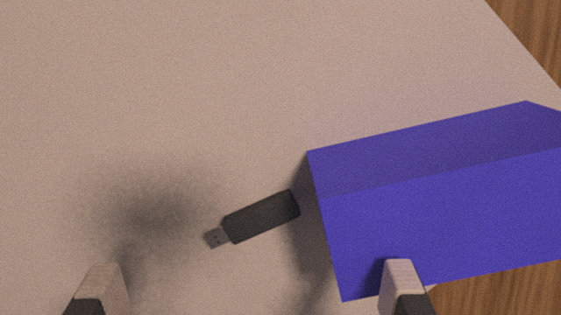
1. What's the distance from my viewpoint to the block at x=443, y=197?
12.7 cm
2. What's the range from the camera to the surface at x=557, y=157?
12.3 cm
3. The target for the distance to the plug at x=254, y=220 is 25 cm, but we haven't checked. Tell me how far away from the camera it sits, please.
17.7 cm
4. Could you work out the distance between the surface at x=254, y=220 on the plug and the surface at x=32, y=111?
11.5 cm
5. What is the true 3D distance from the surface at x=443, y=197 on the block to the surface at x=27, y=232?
20.2 cm
